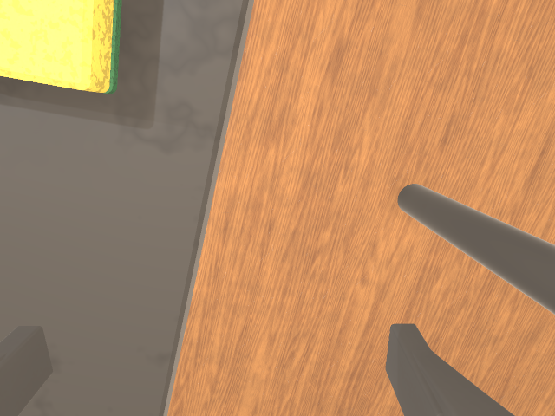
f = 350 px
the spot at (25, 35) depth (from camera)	10.5 centimetres
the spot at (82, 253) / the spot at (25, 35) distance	8.4 centimetres
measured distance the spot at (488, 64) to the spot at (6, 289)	111.8 centimetres
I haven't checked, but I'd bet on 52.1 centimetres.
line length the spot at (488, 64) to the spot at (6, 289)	111.8 centimetres
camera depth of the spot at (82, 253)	15 centimetres
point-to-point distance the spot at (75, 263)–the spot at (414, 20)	100.1 centimetres
